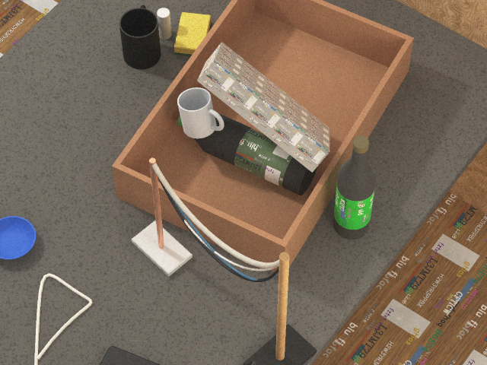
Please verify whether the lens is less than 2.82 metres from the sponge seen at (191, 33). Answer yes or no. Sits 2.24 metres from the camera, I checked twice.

Yes

